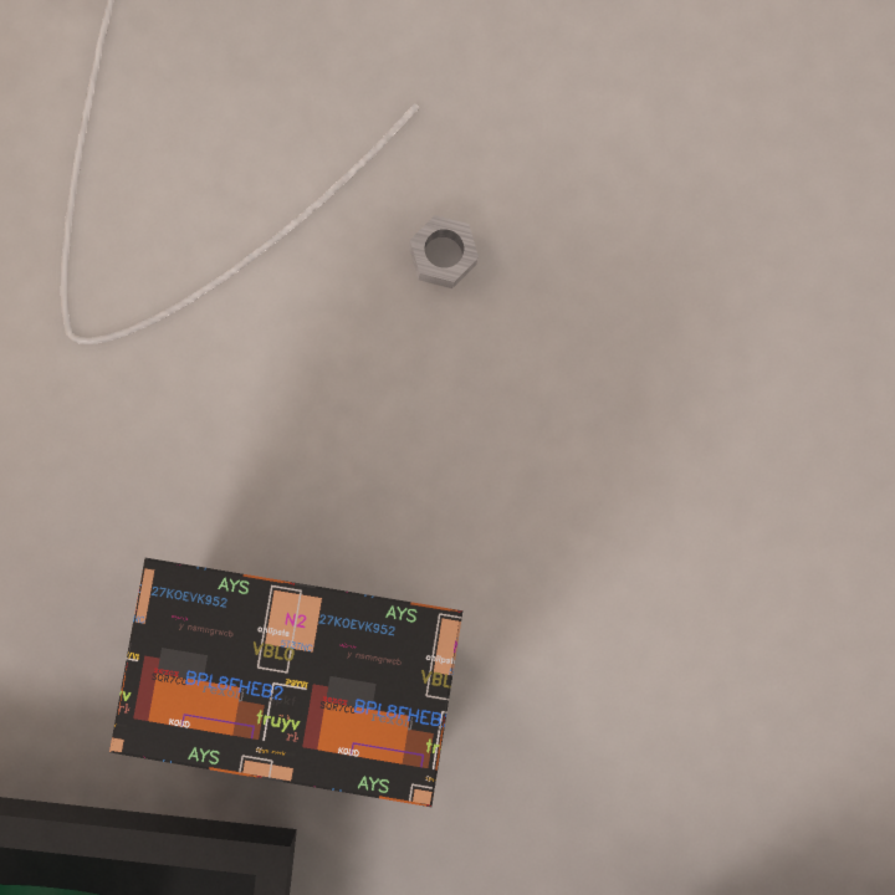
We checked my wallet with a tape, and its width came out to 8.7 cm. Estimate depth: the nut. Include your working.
Physical size: about 2.9 cm
Endpoints: (409, 243), (477, 260)
Apparent size = sqrt((477 - 409)^2 + (260 - 243)^2) = 70 px
Focal length: about 1780 px
Depth = focal length * physical size / apparent size = 1780 * 2.9 / 70 = 73.7 cm
